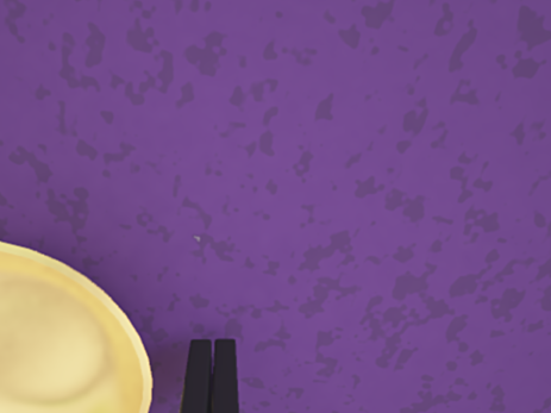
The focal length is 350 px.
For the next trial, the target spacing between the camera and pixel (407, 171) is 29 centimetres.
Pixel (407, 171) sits 13 centimetres from the camera.
